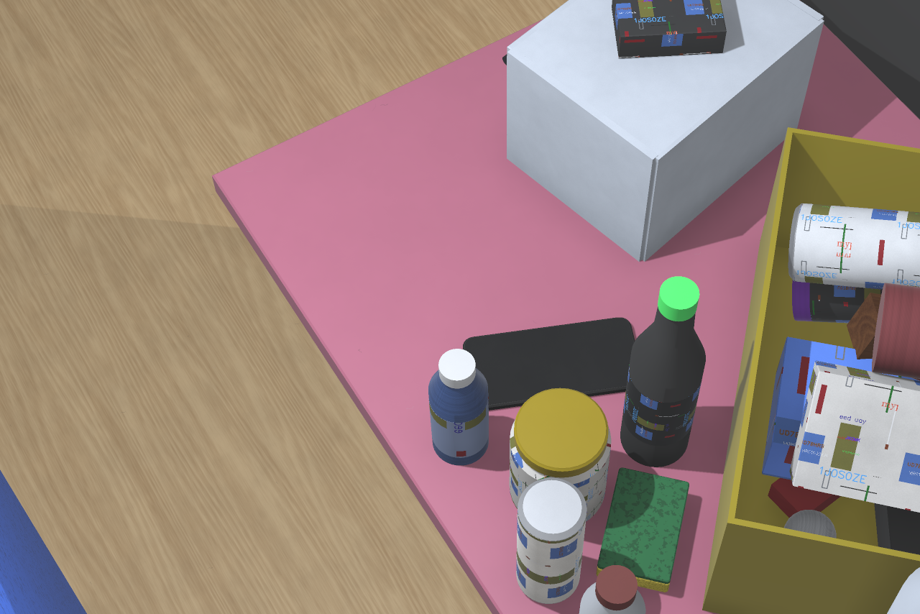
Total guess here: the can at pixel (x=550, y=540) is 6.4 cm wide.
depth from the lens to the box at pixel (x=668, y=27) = 137.4 cm
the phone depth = 139.6 cm
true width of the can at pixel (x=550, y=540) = 5.1 cm
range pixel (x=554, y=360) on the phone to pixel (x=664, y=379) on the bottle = 18.9 cm
